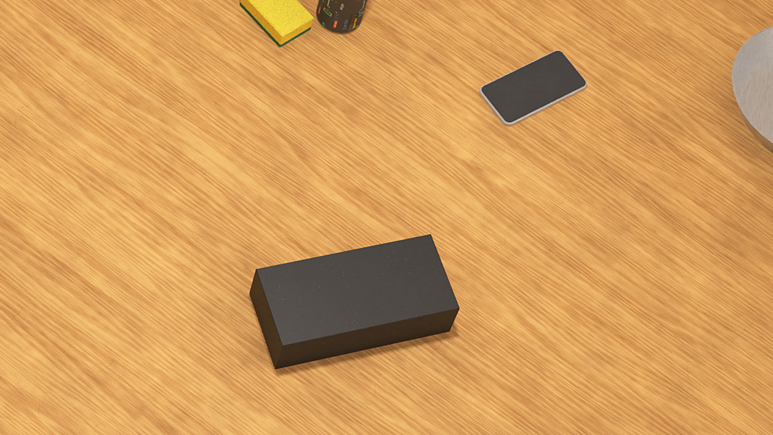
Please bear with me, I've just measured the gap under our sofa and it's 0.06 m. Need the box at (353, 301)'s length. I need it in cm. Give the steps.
Distance from the camera ≈ 282.5 cm
Edges: (258, 320), (448, 279)
Apparent size = sqrt((448 - 258)^2 + (320 - 279)^2) = 194 px
Focal length ≈ 2180 px
Physical size = distance from the camera * apparent size / focal length = 282.5 * 194 / 2180 = 25.1 cm
